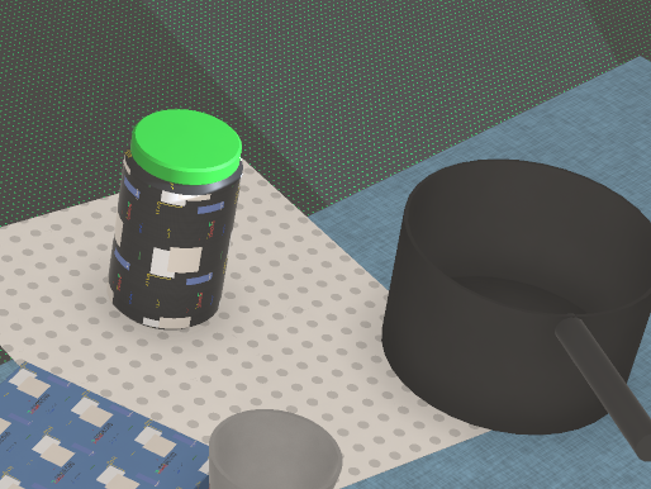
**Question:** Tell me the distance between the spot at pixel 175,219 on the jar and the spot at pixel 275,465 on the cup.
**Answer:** It's about 0.2m.

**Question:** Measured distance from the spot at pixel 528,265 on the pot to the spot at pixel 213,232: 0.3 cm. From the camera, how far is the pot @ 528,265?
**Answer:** 2m.

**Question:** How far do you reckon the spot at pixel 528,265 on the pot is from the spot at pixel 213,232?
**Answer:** I think there's been a mix-up: it looks like 0.3m, not 0.3 cm.

